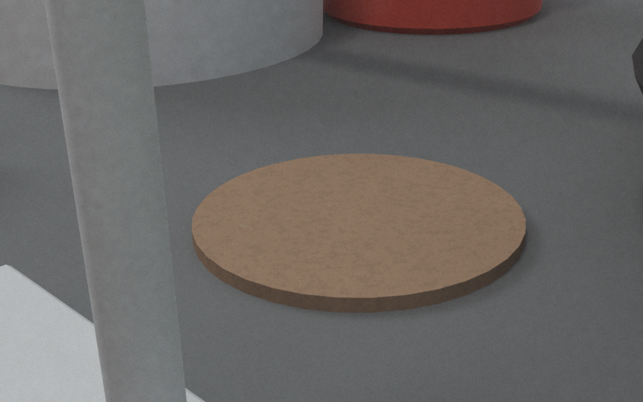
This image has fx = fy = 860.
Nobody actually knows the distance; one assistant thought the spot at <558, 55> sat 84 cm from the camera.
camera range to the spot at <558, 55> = 40 cm
